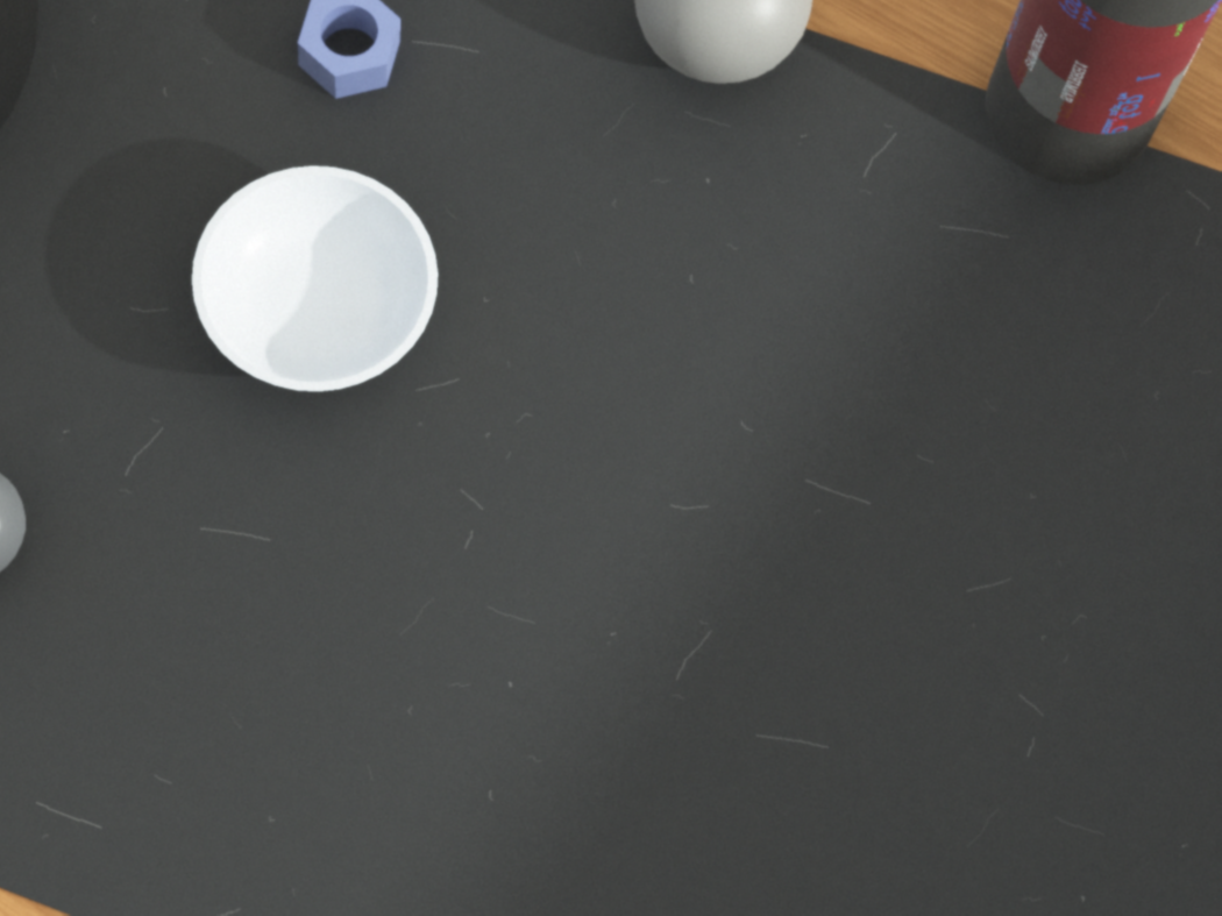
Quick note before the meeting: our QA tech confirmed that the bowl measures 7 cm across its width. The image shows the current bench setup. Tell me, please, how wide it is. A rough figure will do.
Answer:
7 cm
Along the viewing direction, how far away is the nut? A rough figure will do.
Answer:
95 cm
